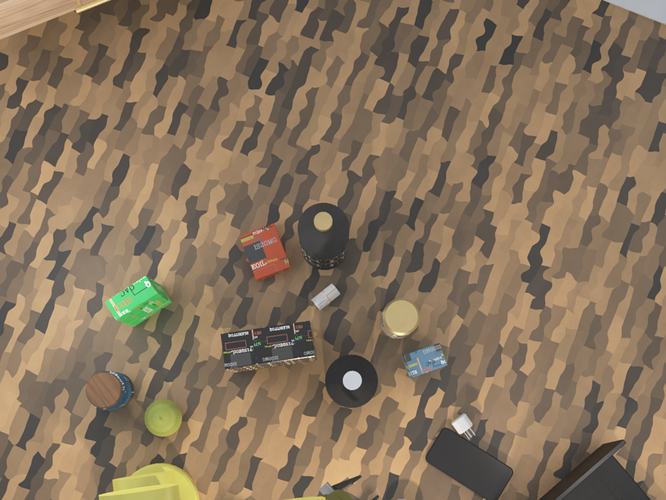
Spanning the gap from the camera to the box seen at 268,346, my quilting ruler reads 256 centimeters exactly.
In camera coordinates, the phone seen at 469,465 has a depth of 280 centimeters.
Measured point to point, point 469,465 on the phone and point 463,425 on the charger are 11 centimeters apart.
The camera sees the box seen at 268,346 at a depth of 256 centimeters.
